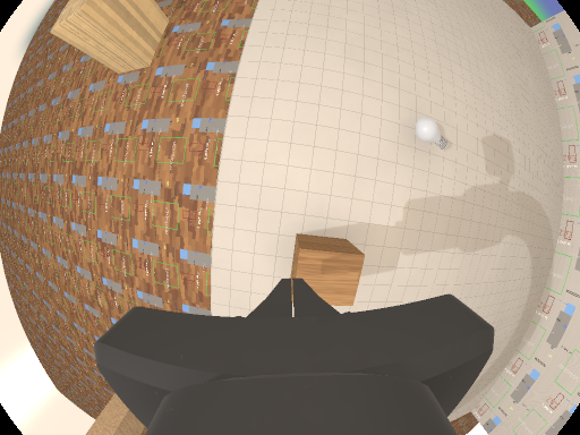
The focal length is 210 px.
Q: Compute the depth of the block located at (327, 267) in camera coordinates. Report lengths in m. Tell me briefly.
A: I'd estimate 0.145 metres.
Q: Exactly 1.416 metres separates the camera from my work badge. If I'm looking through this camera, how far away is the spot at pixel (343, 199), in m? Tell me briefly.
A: I'd estimate 0.189 metres.
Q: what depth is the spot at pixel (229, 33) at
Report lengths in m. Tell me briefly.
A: About 0.835 metres.
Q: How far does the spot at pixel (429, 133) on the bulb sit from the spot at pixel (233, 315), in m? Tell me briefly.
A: Straight line: 0.265 metres.
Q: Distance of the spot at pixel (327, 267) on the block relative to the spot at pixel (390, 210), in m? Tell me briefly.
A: Looks like 0.094 metres.
